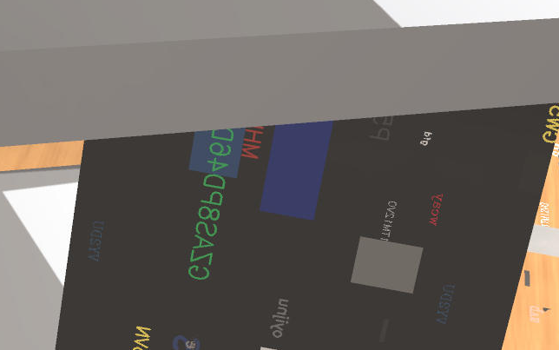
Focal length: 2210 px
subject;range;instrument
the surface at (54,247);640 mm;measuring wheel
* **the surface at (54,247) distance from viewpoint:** 640 mm
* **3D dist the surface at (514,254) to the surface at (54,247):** 215 mm
